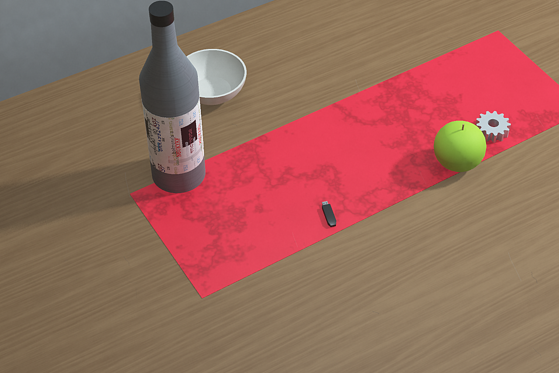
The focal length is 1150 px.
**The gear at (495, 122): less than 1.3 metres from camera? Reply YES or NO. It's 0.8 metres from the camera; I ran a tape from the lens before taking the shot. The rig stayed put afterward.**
YES.

